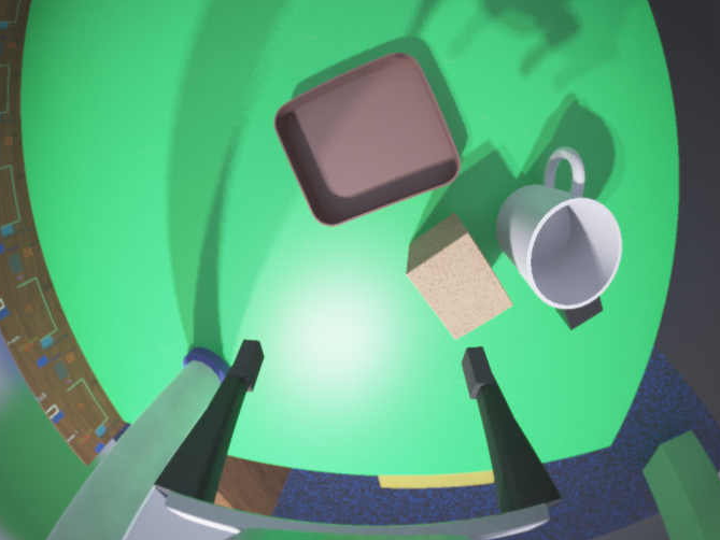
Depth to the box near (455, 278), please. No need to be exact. 21 cm
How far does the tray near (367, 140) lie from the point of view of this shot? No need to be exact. 26 cm
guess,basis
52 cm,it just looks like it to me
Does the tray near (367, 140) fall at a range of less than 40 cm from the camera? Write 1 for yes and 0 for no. 1
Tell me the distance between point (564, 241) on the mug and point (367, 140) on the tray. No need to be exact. 22 cm
